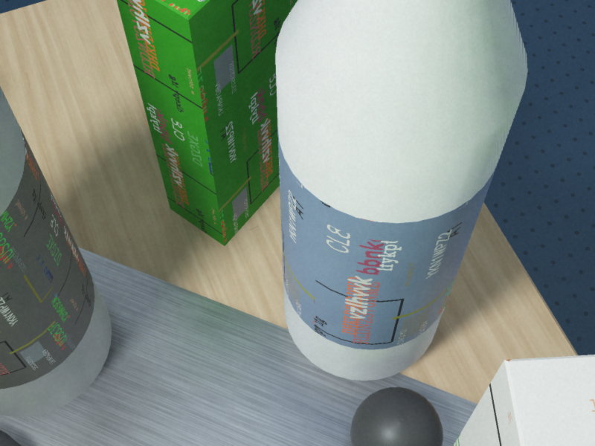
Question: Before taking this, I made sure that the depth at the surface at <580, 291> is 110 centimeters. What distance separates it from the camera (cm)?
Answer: 110 centimeters

